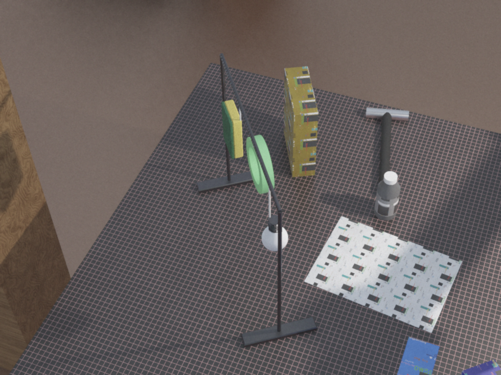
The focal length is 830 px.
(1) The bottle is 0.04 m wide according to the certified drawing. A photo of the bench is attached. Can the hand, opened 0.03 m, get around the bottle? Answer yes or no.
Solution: No.
